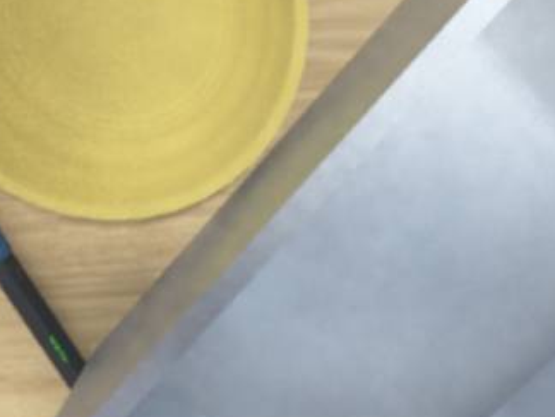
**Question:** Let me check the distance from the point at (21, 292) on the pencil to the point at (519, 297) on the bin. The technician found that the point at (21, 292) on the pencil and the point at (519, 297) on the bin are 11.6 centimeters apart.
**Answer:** 11.6 centimeters

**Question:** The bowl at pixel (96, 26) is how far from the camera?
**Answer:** 18.7 centimeters

